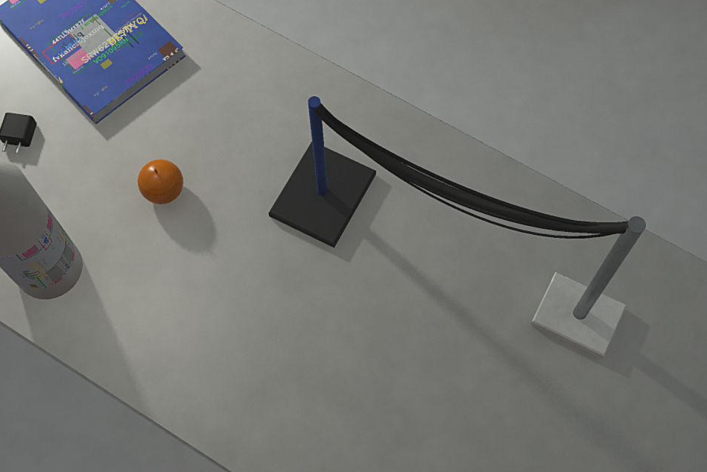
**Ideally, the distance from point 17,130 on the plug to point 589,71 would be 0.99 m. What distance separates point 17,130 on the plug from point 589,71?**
My estimate is 1.26 m.

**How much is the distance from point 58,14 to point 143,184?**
Just about 0.32 m.

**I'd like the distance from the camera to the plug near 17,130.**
Maybe 1.35 m.

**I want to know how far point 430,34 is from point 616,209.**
I'd say 0.56 m.

